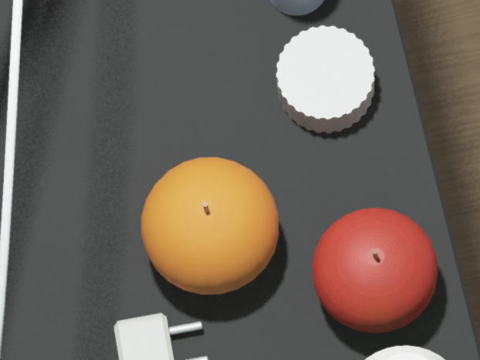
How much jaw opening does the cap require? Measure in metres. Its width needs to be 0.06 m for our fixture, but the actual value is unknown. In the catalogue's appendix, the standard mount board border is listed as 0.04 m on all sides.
0.05 m
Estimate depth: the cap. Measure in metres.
1.36 m
